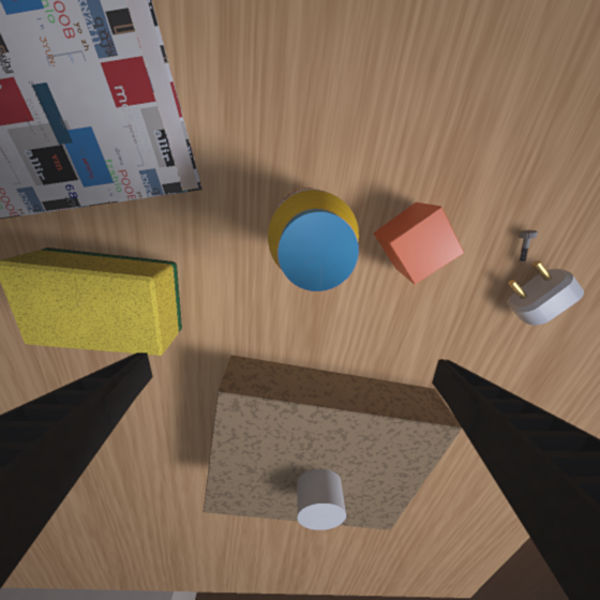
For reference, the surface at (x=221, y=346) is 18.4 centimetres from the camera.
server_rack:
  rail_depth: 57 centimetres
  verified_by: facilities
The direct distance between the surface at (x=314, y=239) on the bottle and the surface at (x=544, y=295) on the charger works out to 16.1 centimetres.
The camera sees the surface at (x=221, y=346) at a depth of 18.4 centimetres.
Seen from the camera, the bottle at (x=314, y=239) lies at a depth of 7.9 centimetres.
